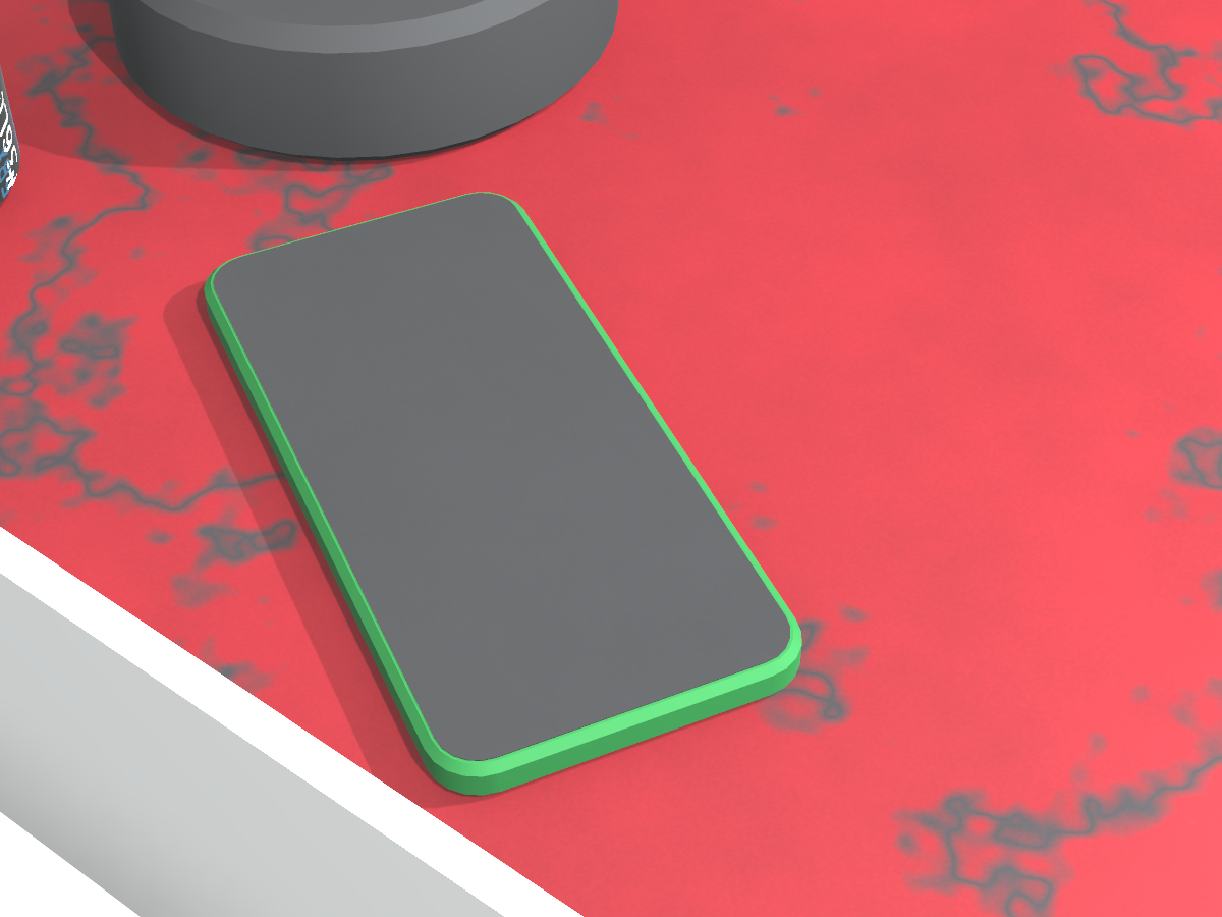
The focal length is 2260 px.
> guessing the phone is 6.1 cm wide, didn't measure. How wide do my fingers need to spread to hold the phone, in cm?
The phone measures 6.9 cm across.
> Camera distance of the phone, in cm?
The phone is at a depth of 41 cm.
